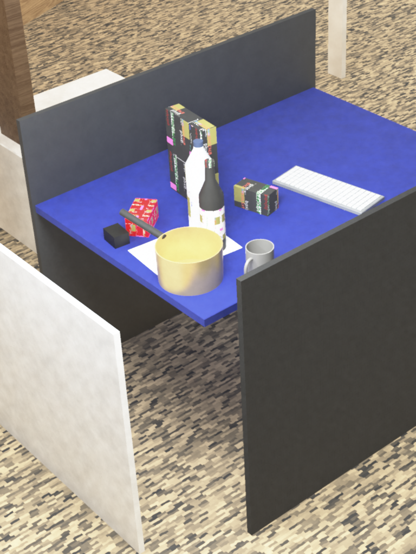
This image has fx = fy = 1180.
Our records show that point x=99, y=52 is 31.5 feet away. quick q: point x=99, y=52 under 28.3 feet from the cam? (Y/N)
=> N
